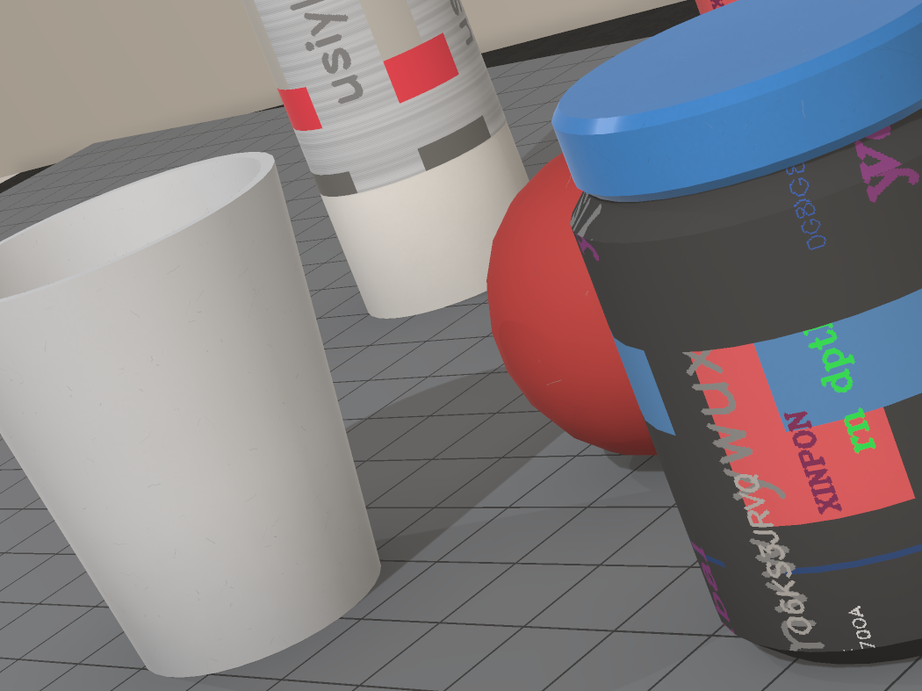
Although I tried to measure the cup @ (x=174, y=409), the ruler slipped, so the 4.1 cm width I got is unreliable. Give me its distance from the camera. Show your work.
Real size ≈ 6.7 cm
Endpoints: (34, 487), (328, 366)
Size in the image = √((328 − 34)² + (487 − 366)²) = 318 px
Focal length ≈ 2570 px
Depth = focal length × real size ÷ size in the image = 2570 × 6.7 ÷ 318 = 54.1 cm
